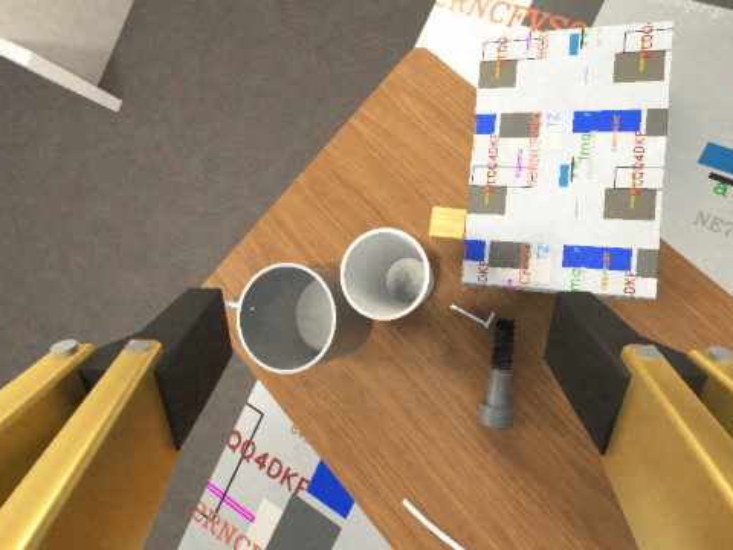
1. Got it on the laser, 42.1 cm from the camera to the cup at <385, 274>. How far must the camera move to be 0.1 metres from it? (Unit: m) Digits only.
0.321
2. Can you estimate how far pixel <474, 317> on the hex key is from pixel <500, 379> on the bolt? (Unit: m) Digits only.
0.063
